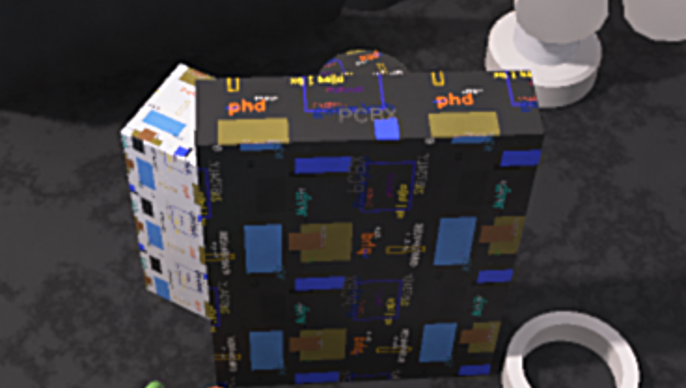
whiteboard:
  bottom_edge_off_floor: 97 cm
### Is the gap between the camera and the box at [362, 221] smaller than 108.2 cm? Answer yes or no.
yes

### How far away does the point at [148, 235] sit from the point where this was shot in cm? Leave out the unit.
93.1

